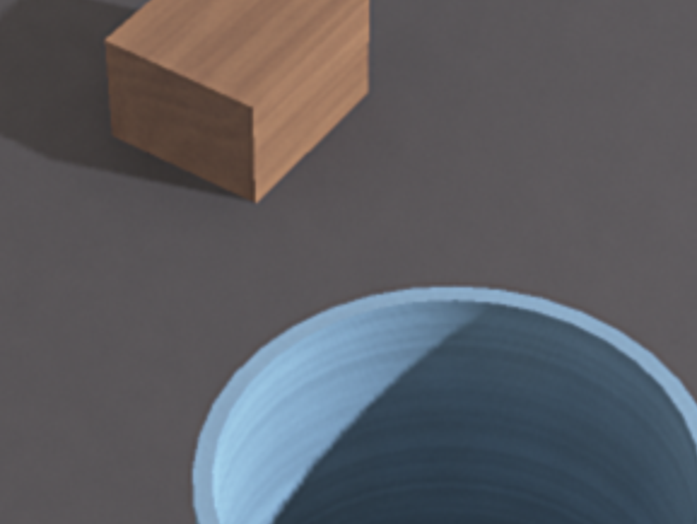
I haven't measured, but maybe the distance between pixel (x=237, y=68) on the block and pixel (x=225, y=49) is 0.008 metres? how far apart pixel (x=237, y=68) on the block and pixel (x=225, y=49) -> 0.007 metres
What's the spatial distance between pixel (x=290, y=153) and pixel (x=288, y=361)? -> 0.176 metres
